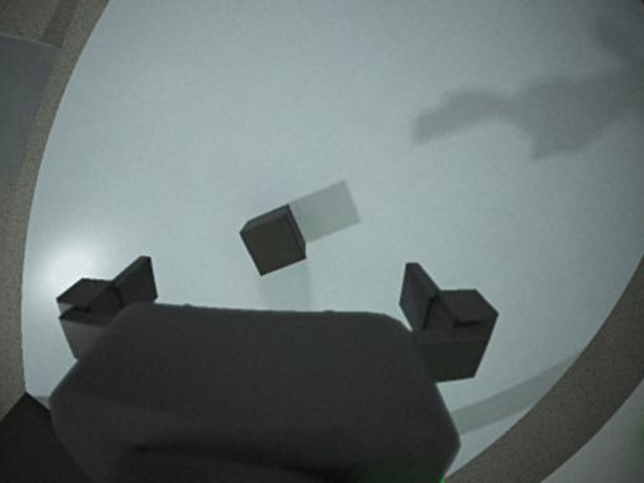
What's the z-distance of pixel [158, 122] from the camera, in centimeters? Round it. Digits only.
20

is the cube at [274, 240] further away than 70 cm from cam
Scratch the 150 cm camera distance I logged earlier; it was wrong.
No

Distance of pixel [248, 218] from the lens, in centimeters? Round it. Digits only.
23

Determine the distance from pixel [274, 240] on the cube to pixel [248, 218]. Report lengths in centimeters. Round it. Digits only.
4

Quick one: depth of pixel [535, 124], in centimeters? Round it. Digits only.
22

